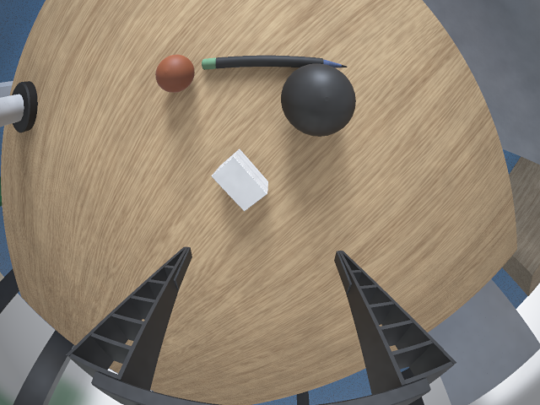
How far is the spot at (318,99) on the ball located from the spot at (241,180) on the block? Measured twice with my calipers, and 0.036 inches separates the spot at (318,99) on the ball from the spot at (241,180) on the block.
That 0.036 inches doesn't fit this picture. I'd estimate 4 inches.
